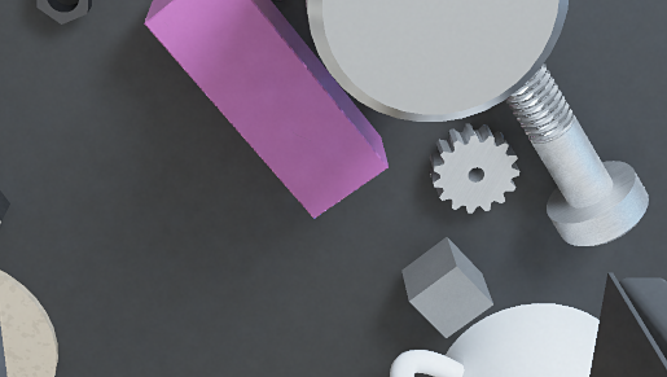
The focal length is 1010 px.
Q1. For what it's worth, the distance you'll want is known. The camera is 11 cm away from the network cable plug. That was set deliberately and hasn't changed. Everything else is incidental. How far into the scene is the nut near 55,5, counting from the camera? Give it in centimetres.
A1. 38

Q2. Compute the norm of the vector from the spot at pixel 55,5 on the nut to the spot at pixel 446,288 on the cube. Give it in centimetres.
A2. 19.5

